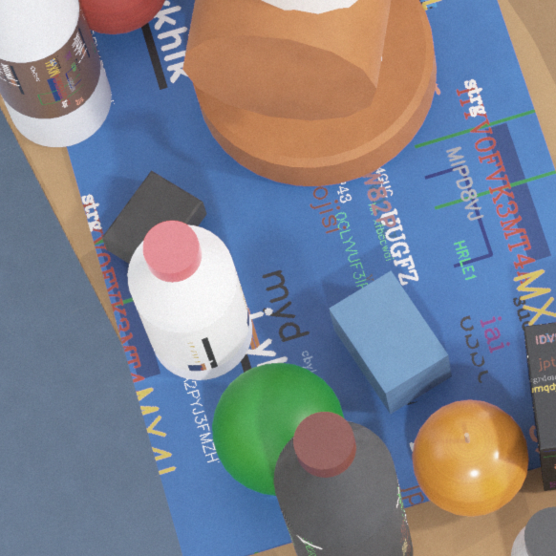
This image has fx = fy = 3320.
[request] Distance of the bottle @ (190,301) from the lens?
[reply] 1.77 metres.
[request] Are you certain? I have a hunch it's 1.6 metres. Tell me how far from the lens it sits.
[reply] 1.77 metres.
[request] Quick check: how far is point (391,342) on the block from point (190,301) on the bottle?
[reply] 0.12 metres.
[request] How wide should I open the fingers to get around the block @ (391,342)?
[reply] 0.04 metres.
